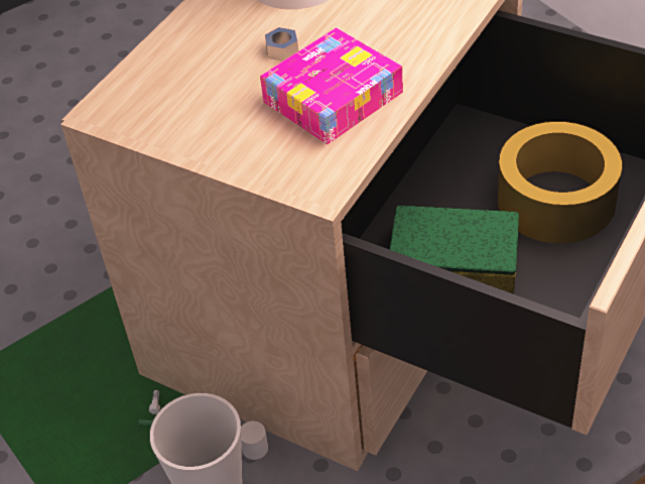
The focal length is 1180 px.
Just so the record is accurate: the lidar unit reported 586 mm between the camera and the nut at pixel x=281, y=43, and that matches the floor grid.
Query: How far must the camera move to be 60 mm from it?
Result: 526 mm
